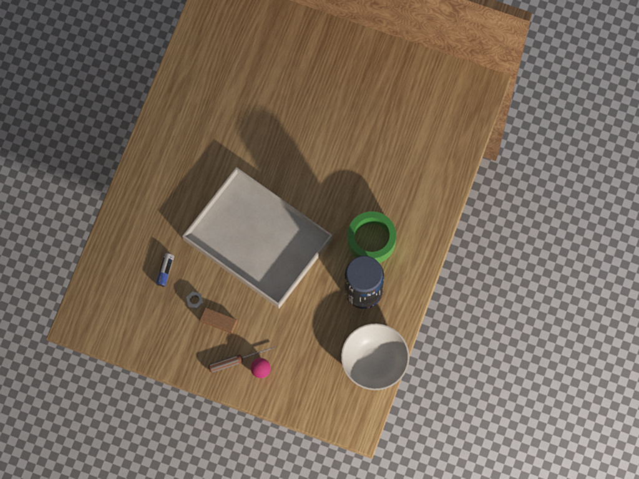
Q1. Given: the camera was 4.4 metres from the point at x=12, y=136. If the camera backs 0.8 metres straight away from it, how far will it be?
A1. 5.2 metres

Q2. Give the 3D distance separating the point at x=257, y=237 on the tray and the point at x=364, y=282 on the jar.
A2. 0.3 metres

